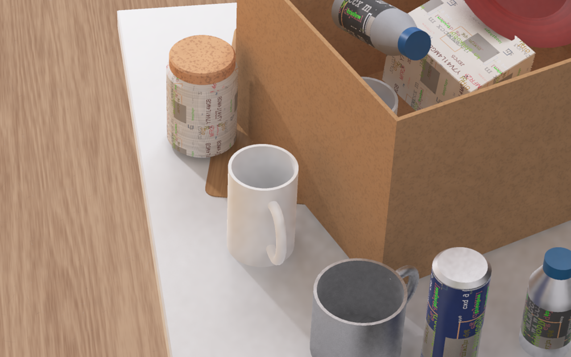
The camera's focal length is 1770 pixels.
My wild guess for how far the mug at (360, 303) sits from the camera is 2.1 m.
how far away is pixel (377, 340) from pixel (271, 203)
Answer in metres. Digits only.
0.2
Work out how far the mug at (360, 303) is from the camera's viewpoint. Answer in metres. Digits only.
1.7
